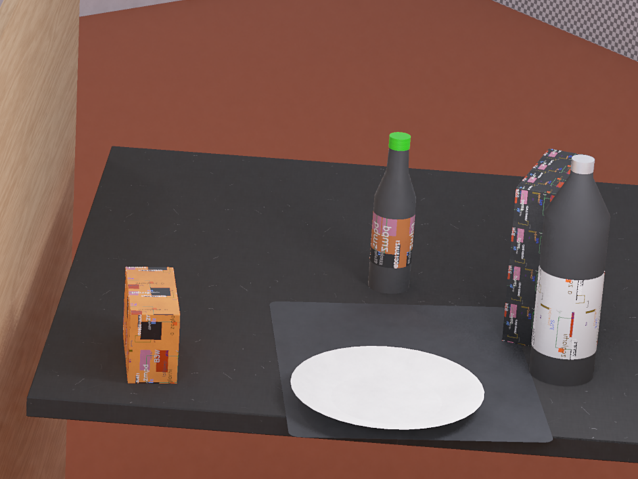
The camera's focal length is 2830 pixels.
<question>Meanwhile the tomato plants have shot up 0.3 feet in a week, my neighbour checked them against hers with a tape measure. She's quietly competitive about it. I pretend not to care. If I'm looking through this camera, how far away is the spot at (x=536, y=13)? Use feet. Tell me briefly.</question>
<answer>Roughly 25 feet.</answer>
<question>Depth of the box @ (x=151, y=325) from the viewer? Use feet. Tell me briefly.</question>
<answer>That's 12.2 feet.</answer>
